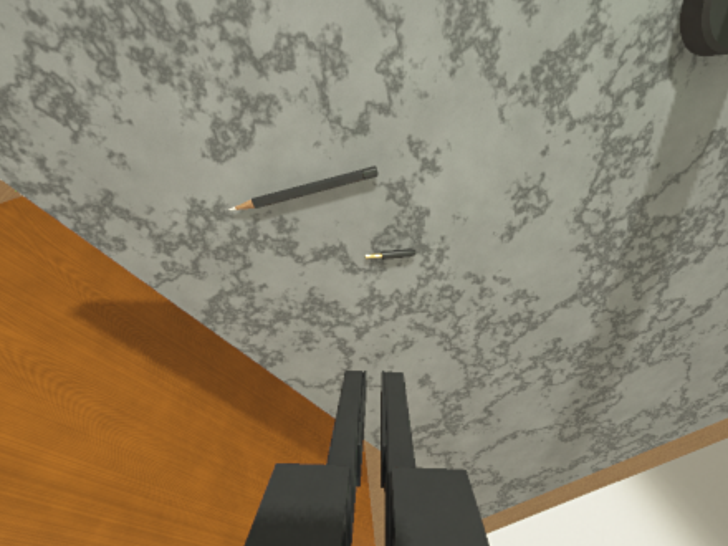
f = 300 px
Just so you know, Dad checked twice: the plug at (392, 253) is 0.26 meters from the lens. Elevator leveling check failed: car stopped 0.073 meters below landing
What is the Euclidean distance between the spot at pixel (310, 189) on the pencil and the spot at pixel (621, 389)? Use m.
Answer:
0.523
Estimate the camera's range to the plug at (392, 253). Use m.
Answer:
0.26
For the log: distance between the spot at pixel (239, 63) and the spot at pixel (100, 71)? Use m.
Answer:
0.08
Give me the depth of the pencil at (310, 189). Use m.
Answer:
0.226
